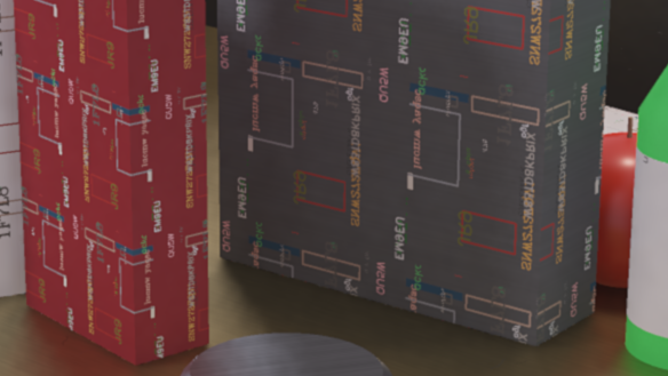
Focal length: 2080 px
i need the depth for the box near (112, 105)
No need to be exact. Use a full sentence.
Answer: In camera coordinates, the box near (112, 105) has a depth of 89 cm.
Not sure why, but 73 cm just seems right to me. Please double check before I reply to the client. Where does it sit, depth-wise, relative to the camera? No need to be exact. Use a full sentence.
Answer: The camera sees the box near (112, 105) at a depth of 89 cm.
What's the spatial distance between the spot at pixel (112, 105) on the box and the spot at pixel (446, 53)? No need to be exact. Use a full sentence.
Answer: In the real scene, the spot at pixel (112, 105) on the box and the spot at pixel (446, 53) are separated by 15 cm, point to point.
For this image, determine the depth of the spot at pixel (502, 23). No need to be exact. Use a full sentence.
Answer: The range from the camera to the spot at pixel (502, 23) is 91 cm.
